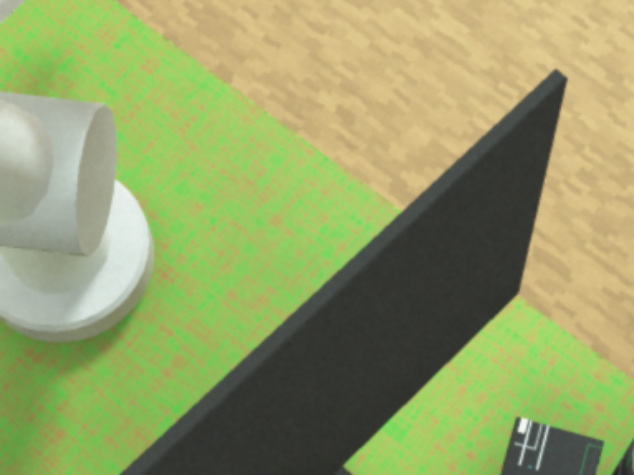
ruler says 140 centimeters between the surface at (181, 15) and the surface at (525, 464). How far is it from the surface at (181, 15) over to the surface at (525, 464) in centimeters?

140

